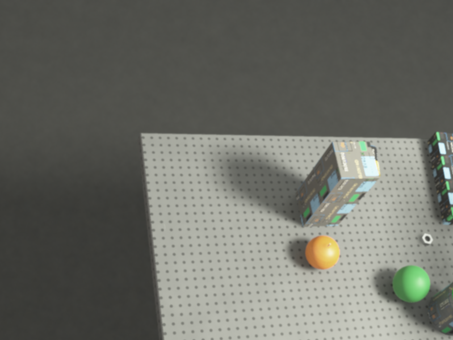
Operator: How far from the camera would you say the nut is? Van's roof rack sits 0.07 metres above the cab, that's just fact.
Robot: Estimated at 1.53 metres.
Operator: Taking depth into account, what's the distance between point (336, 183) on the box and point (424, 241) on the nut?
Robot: About 0.29 metres apart.
